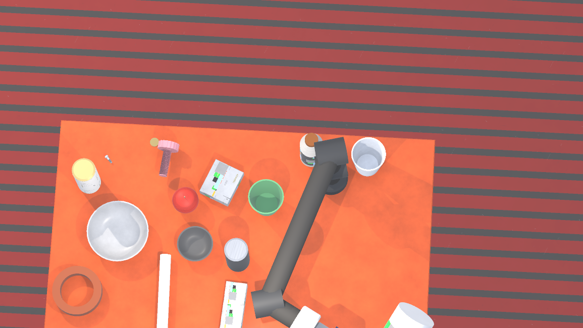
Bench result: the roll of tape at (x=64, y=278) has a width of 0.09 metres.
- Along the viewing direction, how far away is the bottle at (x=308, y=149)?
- 3.81 metres
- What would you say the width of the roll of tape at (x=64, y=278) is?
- 0.09 metres
